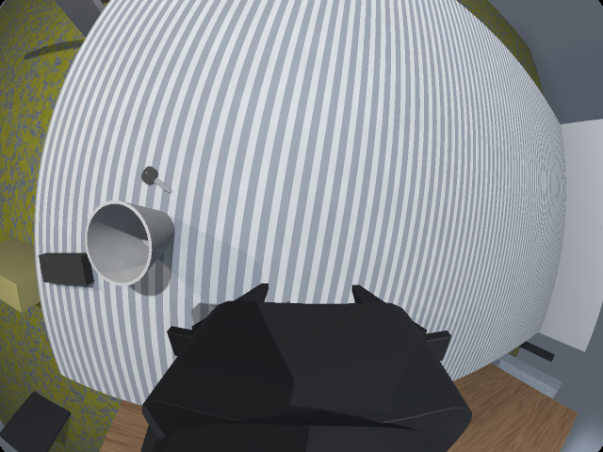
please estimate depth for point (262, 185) ~29.6 cm.
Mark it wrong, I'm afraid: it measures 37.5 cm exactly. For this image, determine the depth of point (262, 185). 37.5 cm.
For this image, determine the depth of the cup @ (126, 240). ~28.2 cm.
